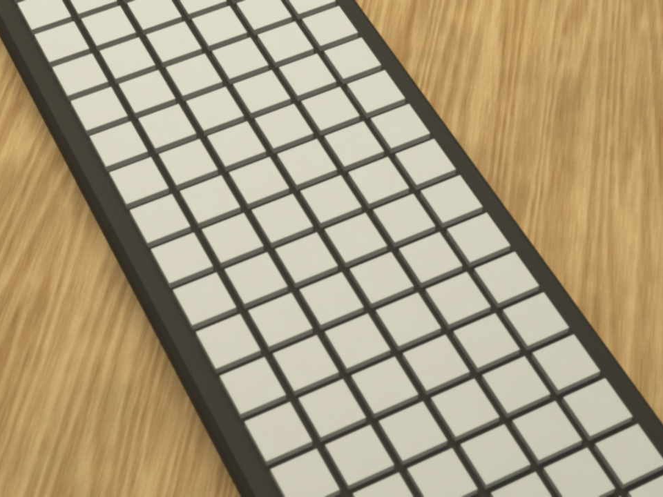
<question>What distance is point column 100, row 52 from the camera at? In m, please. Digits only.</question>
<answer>0.581</answer>
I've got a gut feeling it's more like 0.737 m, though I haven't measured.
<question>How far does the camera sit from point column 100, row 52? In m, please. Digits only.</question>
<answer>0.581</answer>
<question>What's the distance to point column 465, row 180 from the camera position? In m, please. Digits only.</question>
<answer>0.549</answer>
